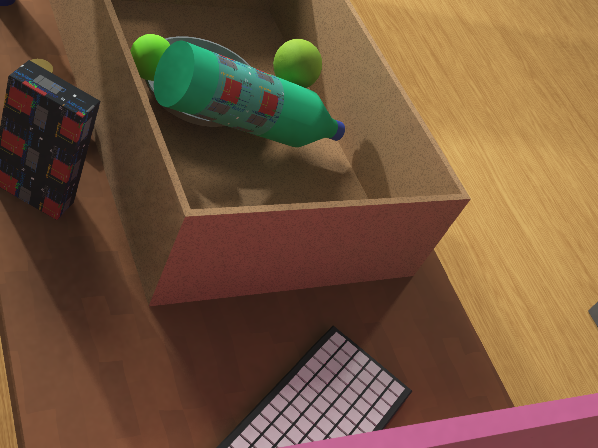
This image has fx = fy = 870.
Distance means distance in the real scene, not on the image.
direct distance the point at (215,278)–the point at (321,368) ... 17.1 centimetres.
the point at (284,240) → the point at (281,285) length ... 10.5 centimetres.
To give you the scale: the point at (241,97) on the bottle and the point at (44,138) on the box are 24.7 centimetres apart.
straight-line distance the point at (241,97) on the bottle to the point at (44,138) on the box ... 24.7 centimetres.
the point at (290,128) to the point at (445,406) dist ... 39.6 centimetres.
